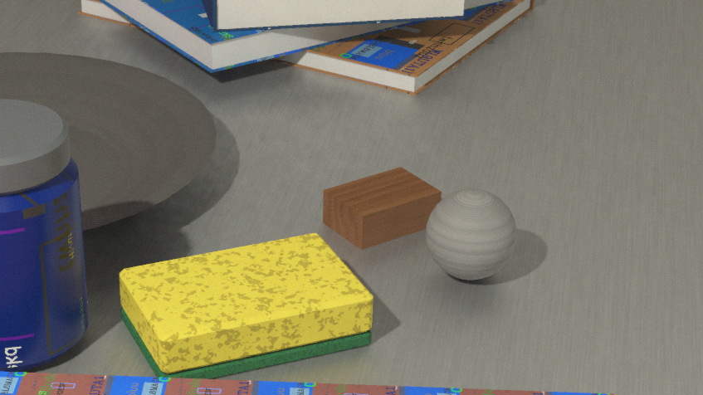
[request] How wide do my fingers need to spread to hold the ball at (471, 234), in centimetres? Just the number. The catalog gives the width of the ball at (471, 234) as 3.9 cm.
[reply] 3.9
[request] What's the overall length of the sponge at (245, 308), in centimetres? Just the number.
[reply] 9.9
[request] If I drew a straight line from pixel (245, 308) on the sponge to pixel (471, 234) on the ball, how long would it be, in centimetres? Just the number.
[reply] 11
